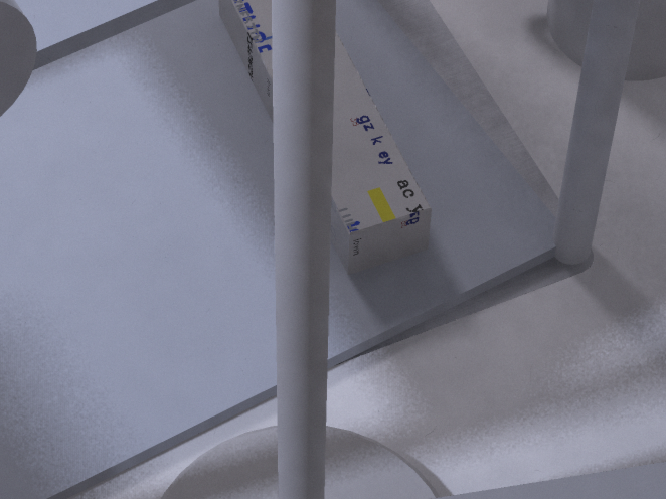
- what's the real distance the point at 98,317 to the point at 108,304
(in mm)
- The distance from the point at 98,317 to the point at 108,304 is 9 mm.
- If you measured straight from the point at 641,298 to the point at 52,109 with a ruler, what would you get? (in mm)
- The point at 641,298 and the point at 52,109 are 332 mm apart.
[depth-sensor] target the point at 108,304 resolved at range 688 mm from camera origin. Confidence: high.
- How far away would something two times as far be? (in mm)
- That comes to 1376 mm.
